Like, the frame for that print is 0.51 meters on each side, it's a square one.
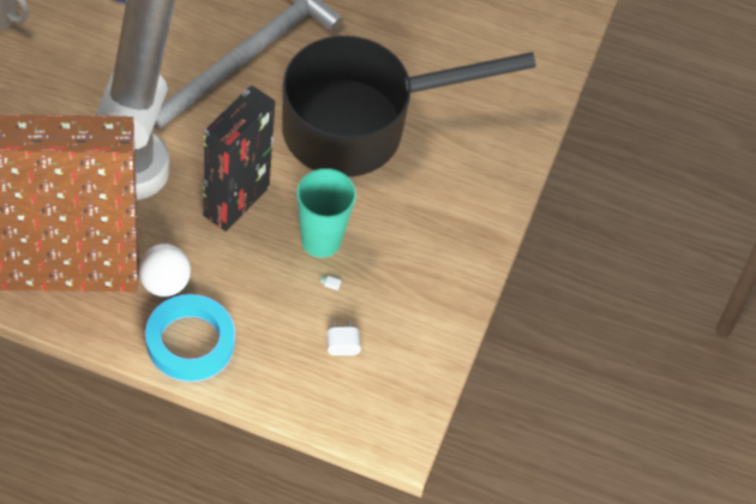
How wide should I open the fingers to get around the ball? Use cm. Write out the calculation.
Depth ≈ 247.9 cm
Endpoints: (146, 288), (182, 252)
Apparent size = √((182 − 146)² + (288 − 252)²) = 51 px
Focal length ≈ 1950 px
Actual size = depth × apparent size ÷ focal length = 247.9 × 51 ÷ 1950 = 6.5 cm
